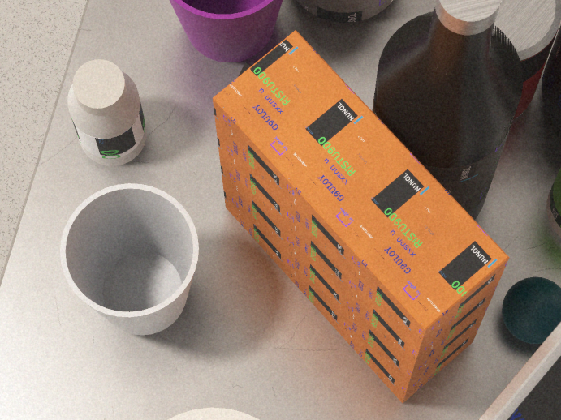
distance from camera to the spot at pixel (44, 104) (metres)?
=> 2.012
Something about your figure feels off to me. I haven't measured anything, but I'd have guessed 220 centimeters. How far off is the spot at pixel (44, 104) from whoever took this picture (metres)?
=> 2.012
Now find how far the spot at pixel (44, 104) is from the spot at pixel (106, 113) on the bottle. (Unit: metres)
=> 0.933
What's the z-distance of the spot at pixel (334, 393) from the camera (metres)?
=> 1.127
